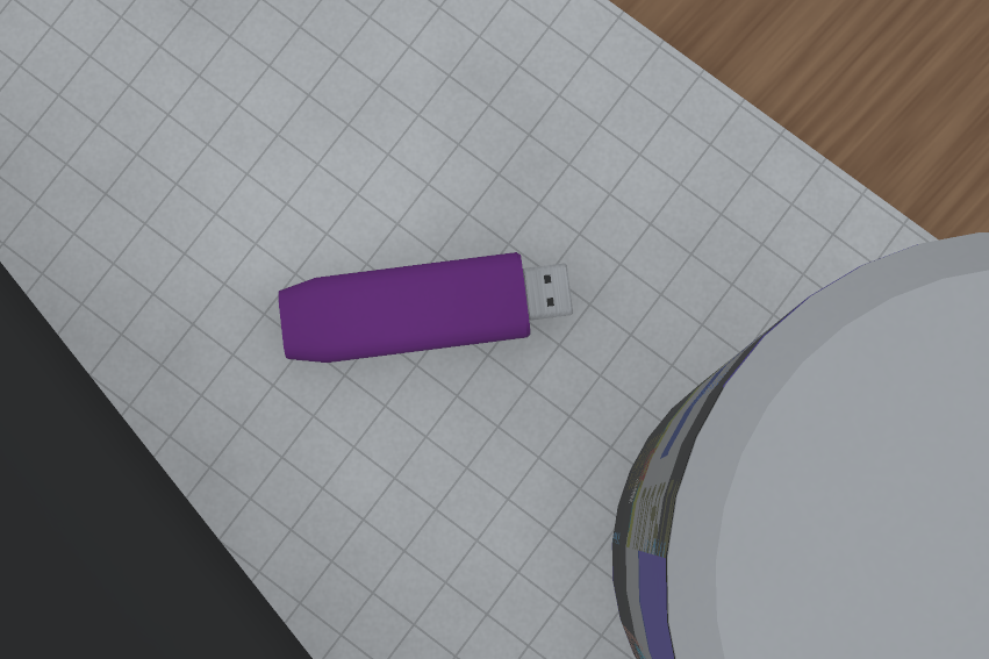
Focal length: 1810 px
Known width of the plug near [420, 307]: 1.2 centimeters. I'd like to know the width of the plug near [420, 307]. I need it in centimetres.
1.2 centimeters wide.
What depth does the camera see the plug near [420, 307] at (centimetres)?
25.2 centimeters.
